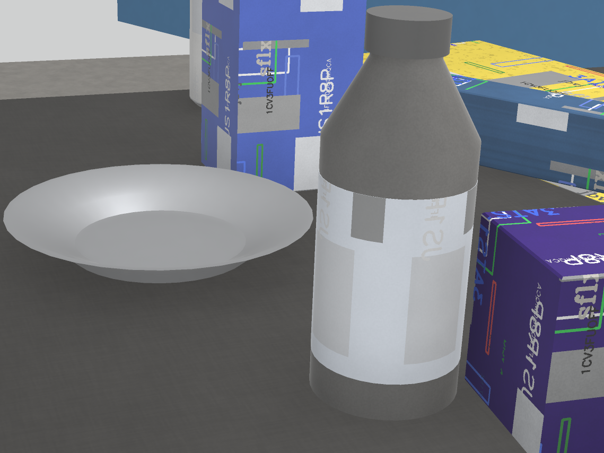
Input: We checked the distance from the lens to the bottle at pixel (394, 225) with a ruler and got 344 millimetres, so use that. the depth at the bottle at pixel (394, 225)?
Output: 344 millimetres.
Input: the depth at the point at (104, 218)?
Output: 522 millimetres.
